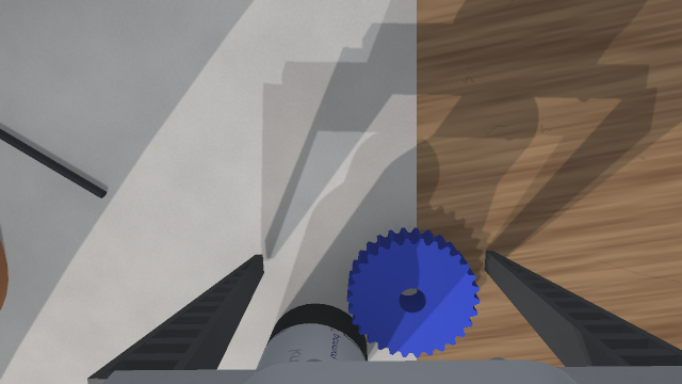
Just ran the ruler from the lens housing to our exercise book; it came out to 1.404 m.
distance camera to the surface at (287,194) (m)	0.141
